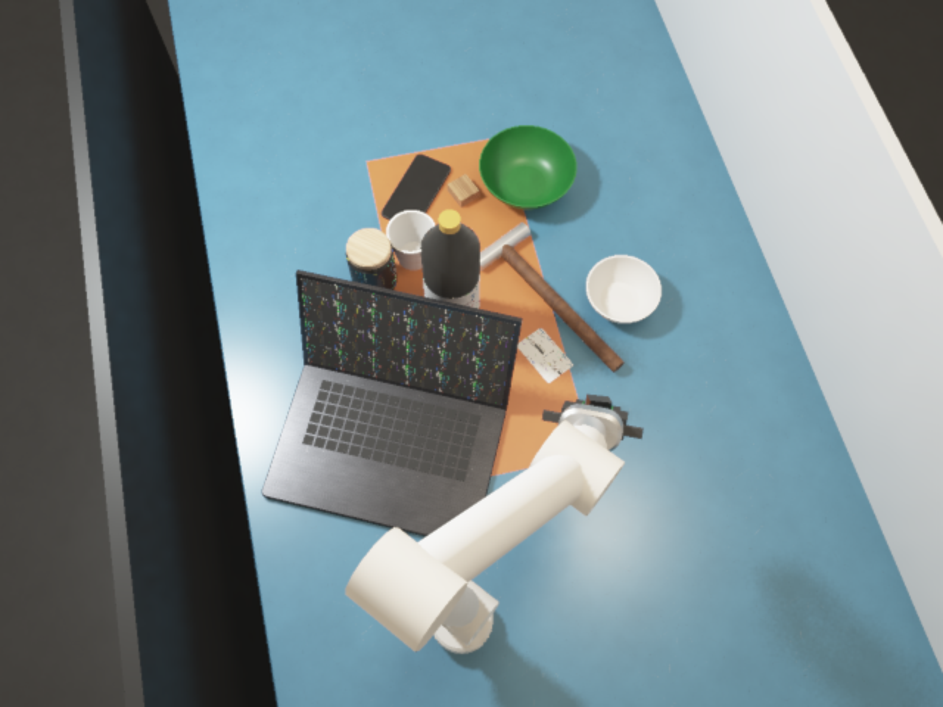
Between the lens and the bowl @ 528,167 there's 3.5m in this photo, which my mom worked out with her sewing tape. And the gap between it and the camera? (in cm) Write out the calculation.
Depth = 350.0 cm (from the question)
There's nothing to calculate: the depth is 350.0 cm.
